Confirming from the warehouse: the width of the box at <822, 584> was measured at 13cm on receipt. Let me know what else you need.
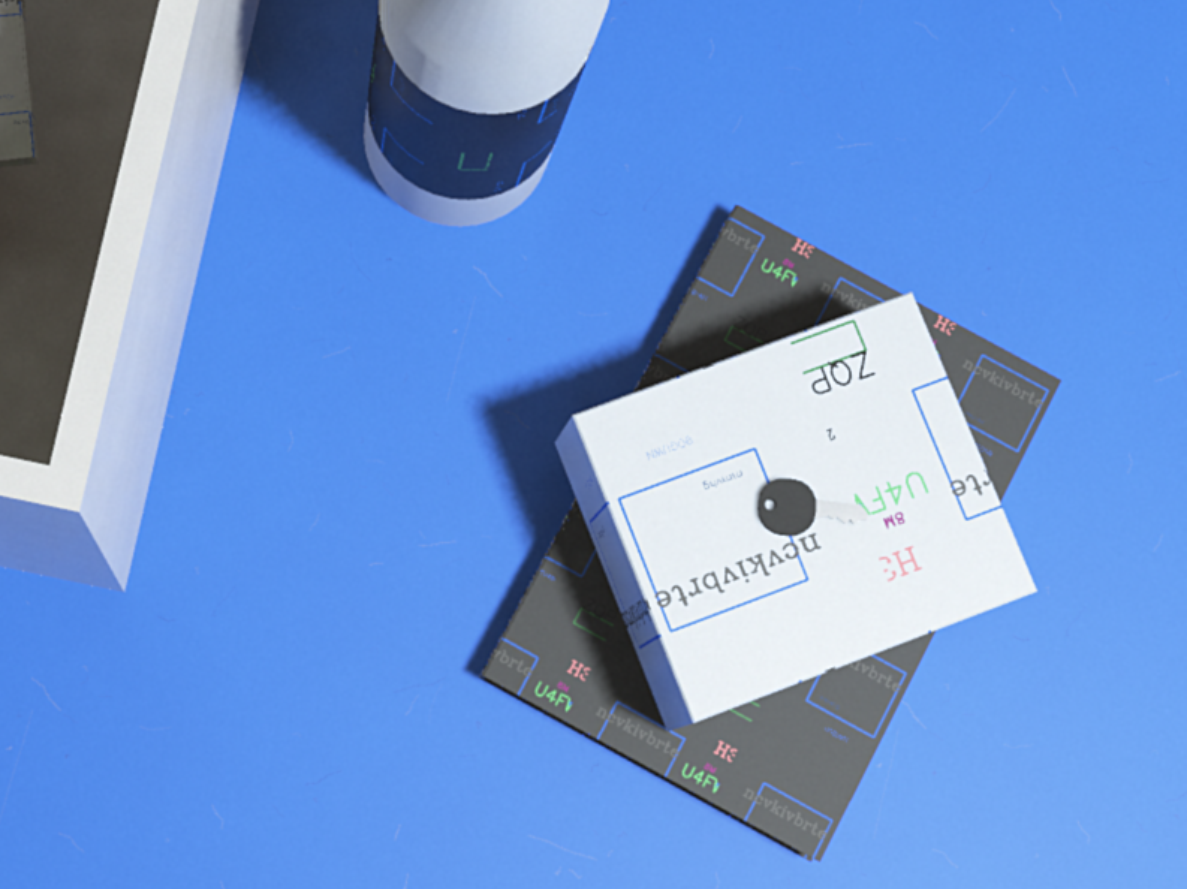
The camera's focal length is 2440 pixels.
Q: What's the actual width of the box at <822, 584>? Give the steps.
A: Actual span = 13.0 cm (your figure)
Answer: 13.0 cm
